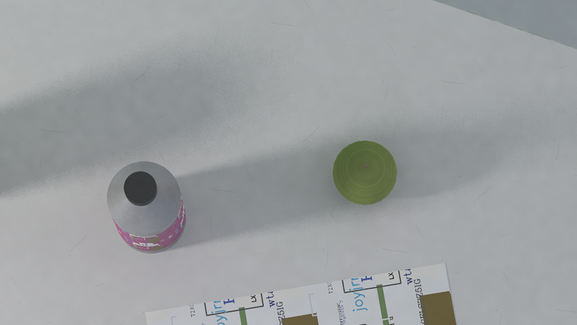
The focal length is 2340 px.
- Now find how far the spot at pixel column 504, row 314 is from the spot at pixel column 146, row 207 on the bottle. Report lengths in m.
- The distance is about 0.38 meters.
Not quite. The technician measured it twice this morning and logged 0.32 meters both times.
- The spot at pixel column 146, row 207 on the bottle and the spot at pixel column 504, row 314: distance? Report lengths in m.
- Straight line: 0.32 meters.
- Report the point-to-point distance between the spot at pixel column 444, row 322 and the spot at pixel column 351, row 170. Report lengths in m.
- Straight line: 0.15 meters.
